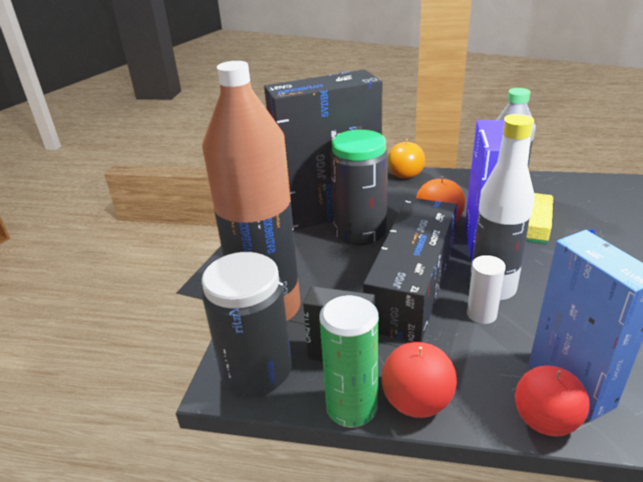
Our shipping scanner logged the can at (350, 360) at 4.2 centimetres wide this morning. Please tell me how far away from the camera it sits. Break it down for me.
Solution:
Physical span = 4.2 cm (from the question)
Opposite edges: (323, 361), (377, 361)
Span in the image = 377 - 323 = 54 px
Focal length ~ 540 px
Depth = focal length * physical span / span in the image = 540 * 4.2 / 54 = 42.0 cm
